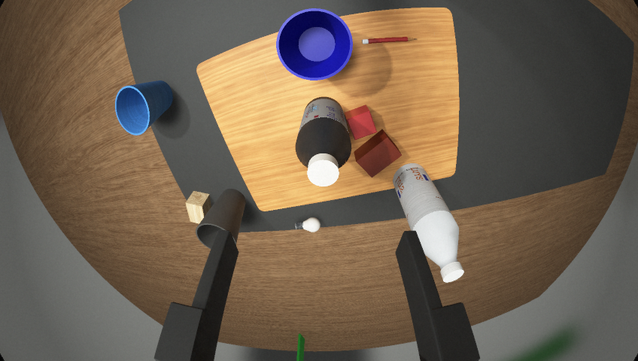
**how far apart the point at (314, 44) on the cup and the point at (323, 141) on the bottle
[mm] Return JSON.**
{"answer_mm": 168}

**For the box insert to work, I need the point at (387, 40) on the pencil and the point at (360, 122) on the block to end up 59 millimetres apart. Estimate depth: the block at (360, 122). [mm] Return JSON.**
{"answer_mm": 323}

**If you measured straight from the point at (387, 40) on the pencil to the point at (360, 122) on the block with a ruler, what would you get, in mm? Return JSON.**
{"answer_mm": 133}

